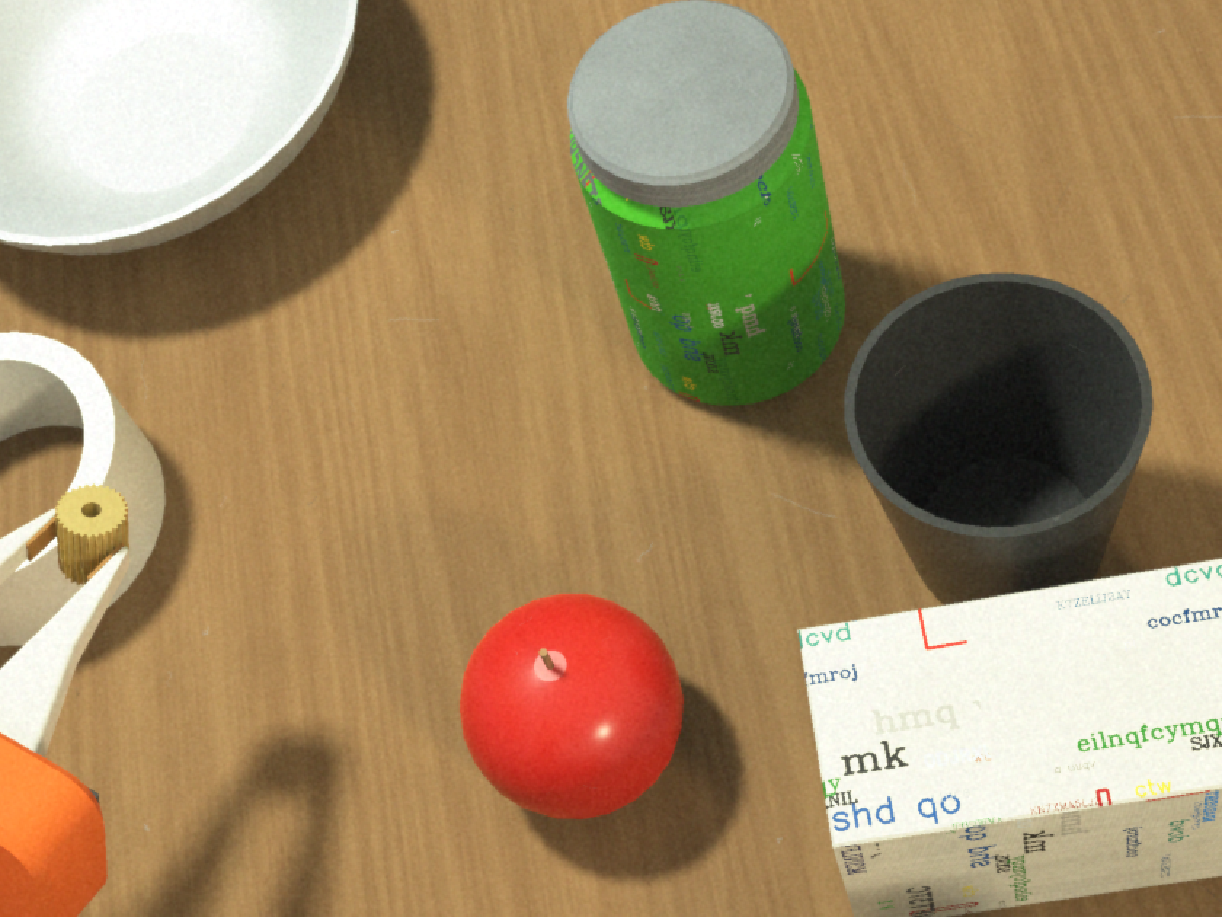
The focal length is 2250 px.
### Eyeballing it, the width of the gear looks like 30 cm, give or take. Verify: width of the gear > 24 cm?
No.

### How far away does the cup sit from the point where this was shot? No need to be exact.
~71 cm.

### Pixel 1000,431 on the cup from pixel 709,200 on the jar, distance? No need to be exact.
~13 cm.

